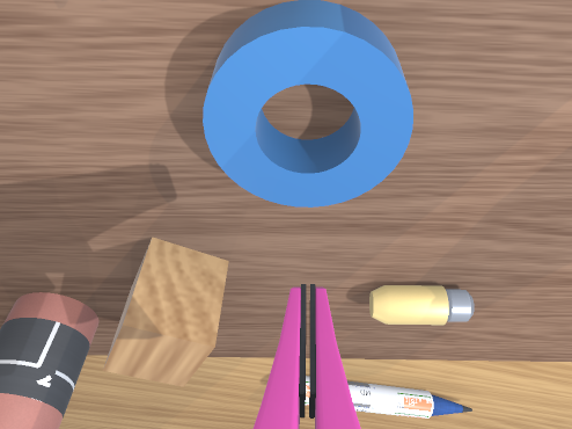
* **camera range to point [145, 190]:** 6.9 inches.
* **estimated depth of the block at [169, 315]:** 6.8 inches.
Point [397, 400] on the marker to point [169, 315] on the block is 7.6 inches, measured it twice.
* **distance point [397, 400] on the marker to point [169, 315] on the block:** 7.6 inches.
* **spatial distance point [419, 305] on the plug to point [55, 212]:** 6.7 inches.
